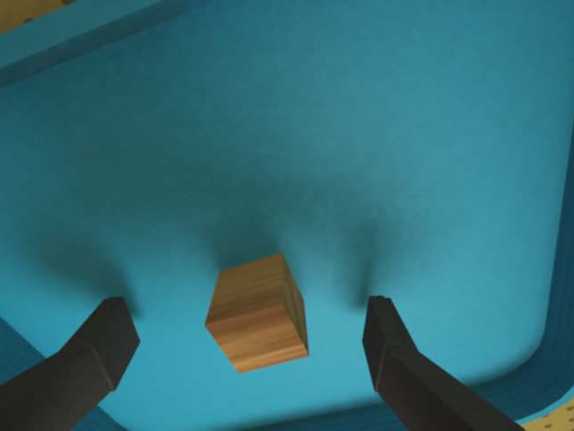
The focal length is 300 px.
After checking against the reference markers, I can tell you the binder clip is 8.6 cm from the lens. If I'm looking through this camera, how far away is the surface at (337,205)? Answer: Seen from the camera, the surface at (337,205) lies at a depth of 10.1 cm.
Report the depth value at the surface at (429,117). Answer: The range from the camera to the surface at (429,117) is 8.8 cm.
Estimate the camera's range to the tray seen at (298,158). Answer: The tray seen at (298,158) sits 9.3 cm from the camera.
